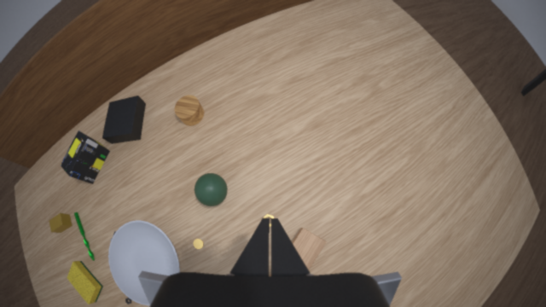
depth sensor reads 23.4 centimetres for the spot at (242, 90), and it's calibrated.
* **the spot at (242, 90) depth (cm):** 23.4
